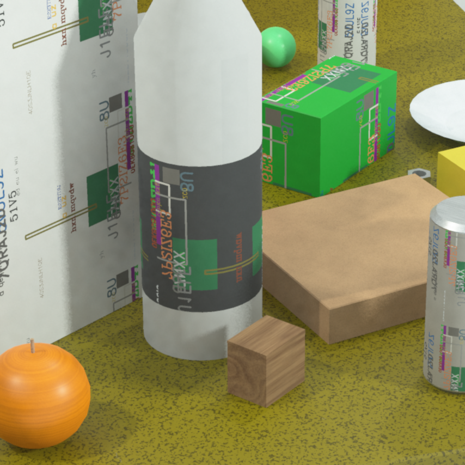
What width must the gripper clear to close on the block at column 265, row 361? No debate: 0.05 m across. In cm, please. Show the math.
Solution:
Physical size = 5.0 cm (as stated)
Answer: 5.0 cm
